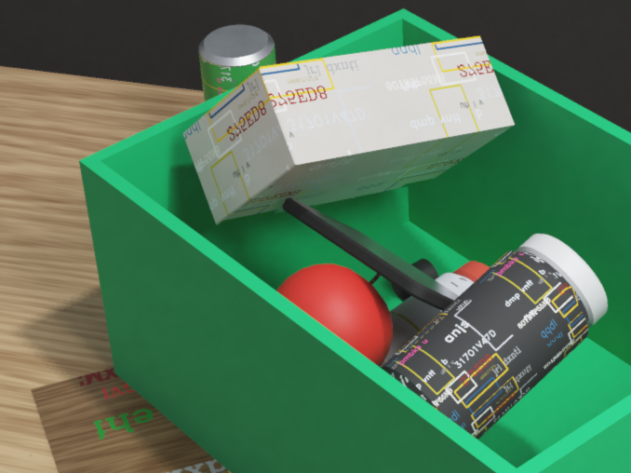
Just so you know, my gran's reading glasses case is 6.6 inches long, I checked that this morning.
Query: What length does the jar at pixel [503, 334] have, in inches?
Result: Estimated 4.6 inches.
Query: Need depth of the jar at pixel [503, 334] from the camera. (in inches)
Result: Roughly 38.4 inches.
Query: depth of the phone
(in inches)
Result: Somewhere near 40.8 inches.
